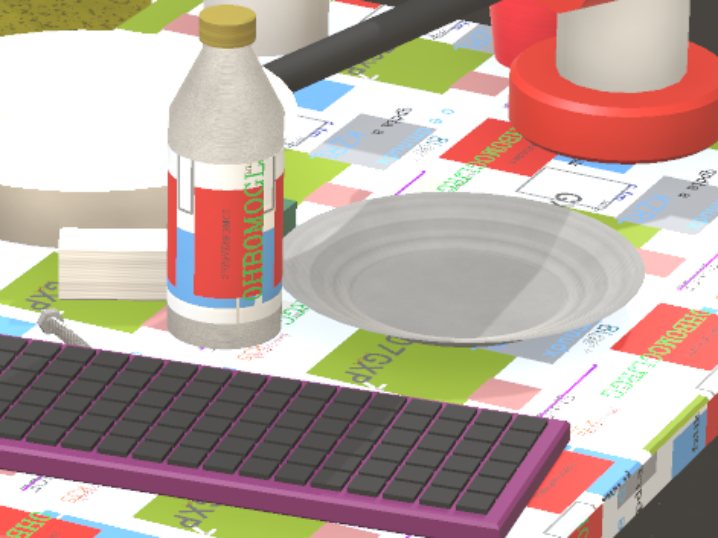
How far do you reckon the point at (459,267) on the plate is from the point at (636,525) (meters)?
Approximately 0.71 metres.

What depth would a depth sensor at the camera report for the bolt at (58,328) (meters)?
Approximately 3 metres.

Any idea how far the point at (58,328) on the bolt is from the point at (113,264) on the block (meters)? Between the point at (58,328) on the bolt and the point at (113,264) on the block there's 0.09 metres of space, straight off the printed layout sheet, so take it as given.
0.09 metres.

